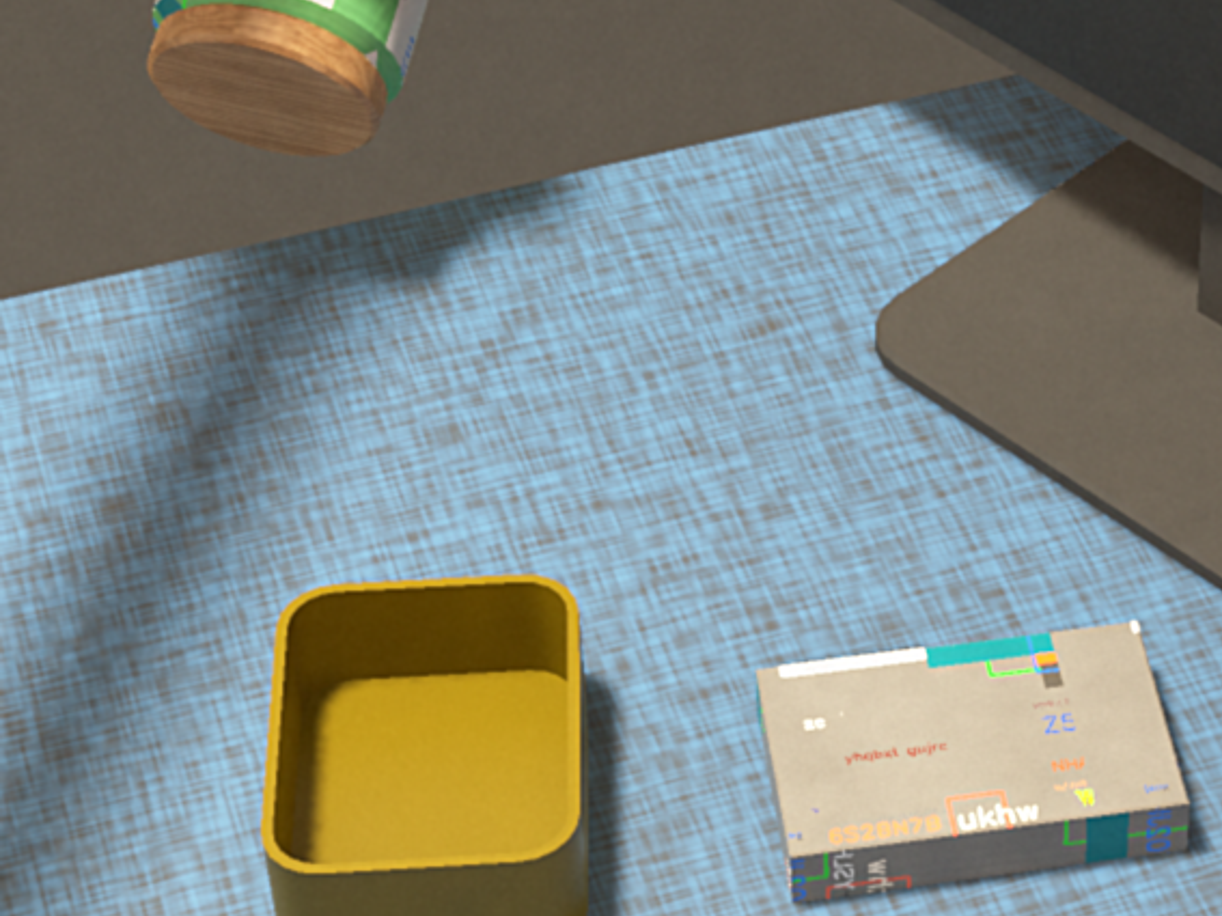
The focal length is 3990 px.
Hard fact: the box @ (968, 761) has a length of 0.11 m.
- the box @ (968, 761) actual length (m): 0.11
